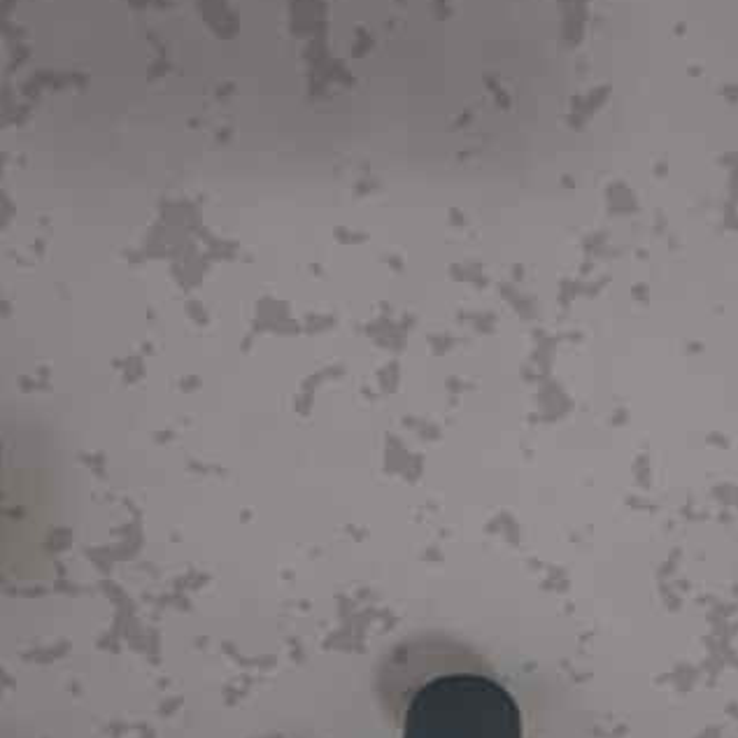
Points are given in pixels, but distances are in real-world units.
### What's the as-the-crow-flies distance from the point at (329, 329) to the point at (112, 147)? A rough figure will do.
about 2in

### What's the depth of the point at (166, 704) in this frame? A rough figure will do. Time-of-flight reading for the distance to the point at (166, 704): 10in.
10in

